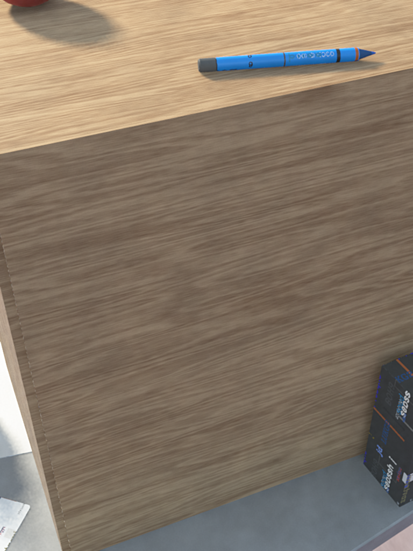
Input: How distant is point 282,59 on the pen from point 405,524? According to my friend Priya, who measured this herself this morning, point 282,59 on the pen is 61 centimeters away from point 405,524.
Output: 61 centimeters
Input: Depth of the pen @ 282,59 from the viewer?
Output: 67.7 centimeters
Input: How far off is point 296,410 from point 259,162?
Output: 35.7 centimeters
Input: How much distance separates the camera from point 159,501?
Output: 92.2 centimeters
